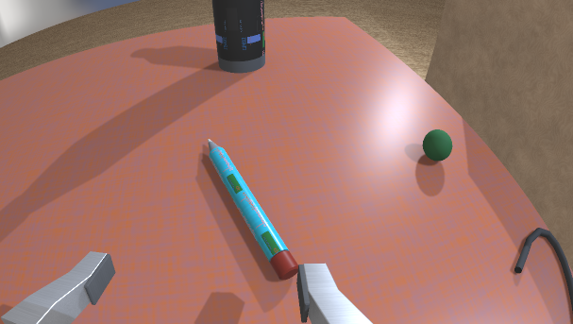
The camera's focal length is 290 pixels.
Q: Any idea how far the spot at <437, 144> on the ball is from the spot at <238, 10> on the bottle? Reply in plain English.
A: 227 millimeters
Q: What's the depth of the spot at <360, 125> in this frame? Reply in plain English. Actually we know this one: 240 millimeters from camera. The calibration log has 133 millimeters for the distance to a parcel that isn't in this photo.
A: 240 millimeters from the camera.
